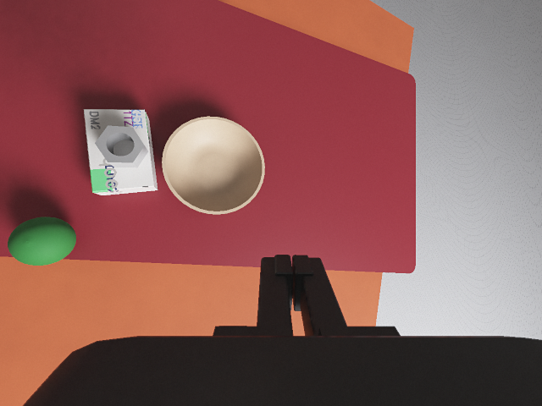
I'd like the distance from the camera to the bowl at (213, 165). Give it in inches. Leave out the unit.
9.9
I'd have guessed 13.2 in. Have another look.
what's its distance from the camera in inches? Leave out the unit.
9.9
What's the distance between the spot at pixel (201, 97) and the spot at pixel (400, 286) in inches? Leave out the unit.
60.8
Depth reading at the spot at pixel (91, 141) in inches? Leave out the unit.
8
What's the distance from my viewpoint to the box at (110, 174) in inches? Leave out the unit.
8
